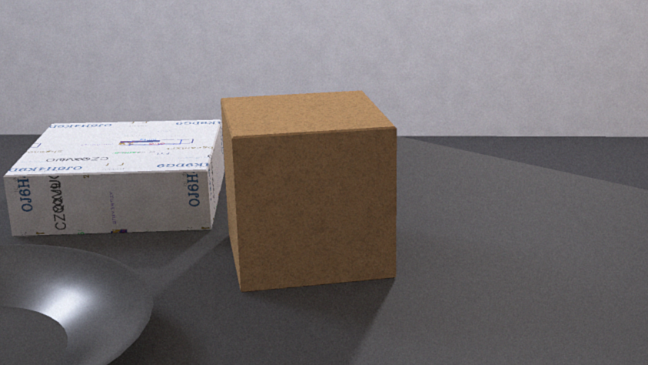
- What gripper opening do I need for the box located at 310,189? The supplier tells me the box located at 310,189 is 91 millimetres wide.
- 91 millimetres.
